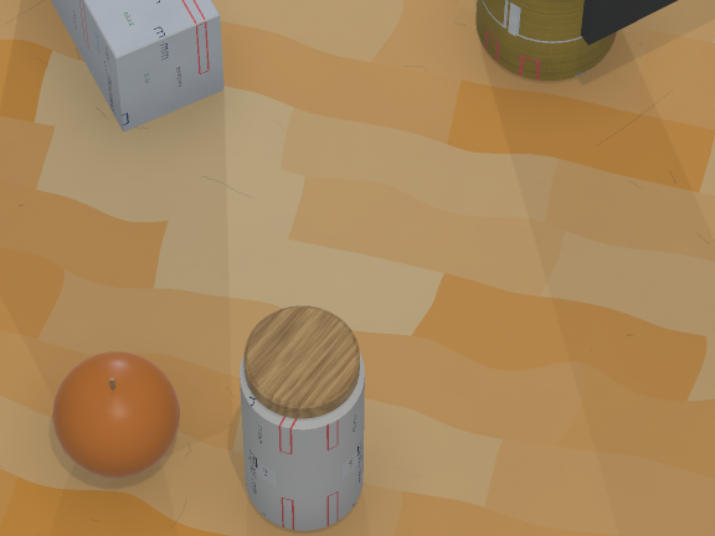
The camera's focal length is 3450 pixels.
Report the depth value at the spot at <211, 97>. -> 6.4 feet
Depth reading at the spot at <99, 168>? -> 6.3 feet
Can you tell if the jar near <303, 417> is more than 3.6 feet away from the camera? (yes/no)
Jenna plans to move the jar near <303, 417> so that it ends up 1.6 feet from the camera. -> yes
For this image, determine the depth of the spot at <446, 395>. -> 6.1 feet
